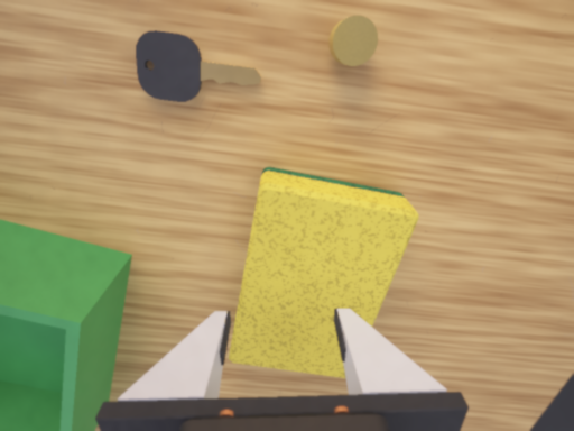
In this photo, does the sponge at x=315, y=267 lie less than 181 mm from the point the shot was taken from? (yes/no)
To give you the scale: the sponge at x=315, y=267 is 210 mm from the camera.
no
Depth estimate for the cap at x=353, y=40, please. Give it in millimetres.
167 mm
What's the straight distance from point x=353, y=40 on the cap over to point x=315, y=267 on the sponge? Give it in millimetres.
130 mm
